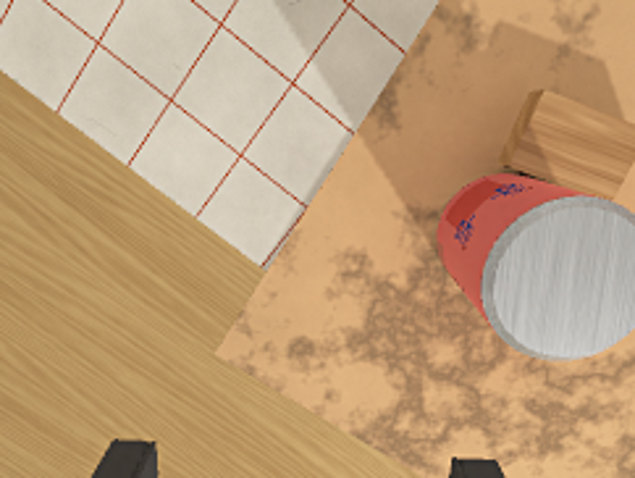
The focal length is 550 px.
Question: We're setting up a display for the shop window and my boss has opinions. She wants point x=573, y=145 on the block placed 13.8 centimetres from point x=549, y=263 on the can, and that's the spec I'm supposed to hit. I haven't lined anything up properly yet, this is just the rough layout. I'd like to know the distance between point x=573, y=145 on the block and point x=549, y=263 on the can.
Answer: About 10.6 centimetres apart.

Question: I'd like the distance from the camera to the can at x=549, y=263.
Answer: The camera is 23.3 centimetres from the can at x=549, y=263.

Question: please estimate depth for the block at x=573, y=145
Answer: Close to 31 centimetres.

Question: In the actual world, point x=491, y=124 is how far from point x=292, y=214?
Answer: Close to 12.8 centimetres.

